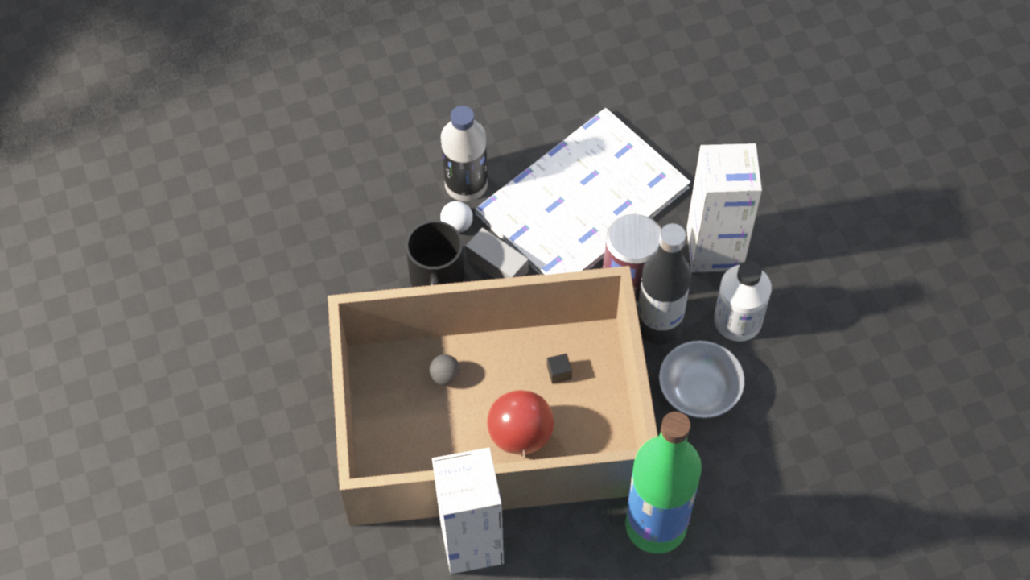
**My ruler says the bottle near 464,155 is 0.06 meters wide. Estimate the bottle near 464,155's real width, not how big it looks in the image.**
0.06 meters.

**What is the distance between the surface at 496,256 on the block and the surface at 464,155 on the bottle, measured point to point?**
0.15 meters.

